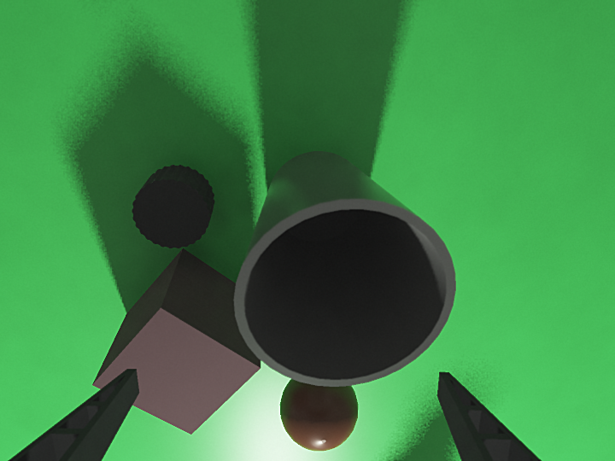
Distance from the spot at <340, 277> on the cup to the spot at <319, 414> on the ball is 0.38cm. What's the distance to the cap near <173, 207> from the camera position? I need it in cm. around 18.4cm
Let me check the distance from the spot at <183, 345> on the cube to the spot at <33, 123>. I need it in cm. around 11.3cm
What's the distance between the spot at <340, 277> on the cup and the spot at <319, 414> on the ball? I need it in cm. That 0.38cm doesn't fit this picture. I'd estimate 7.8cm.
